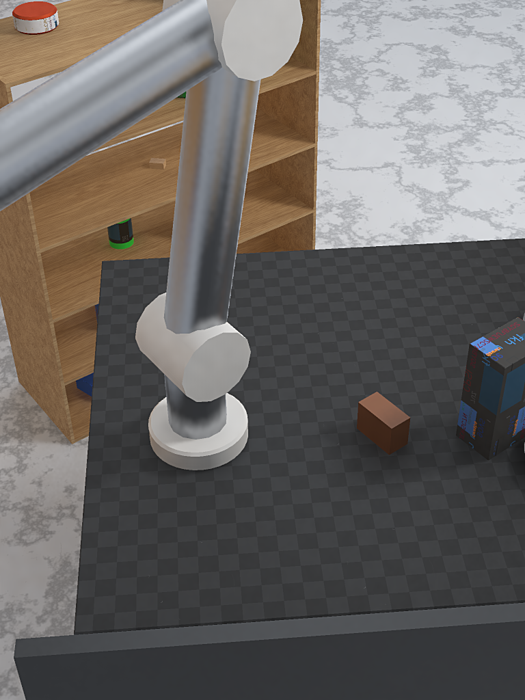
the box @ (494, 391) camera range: 138 centimetres
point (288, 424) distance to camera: 152 centimetres
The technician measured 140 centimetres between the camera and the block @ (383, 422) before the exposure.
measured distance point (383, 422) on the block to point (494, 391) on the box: 16 centimetres
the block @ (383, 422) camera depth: 140 centimetres
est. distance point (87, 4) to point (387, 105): 170 centimetres
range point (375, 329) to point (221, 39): 68 centimetres
